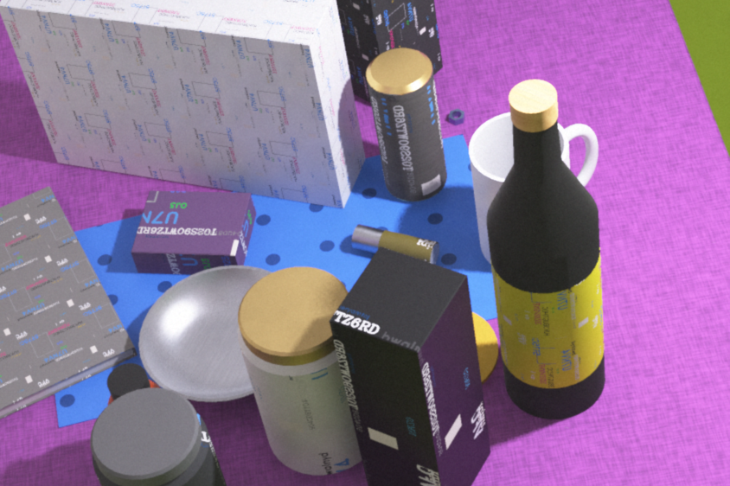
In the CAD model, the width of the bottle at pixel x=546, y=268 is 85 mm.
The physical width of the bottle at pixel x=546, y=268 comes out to 85 mm.
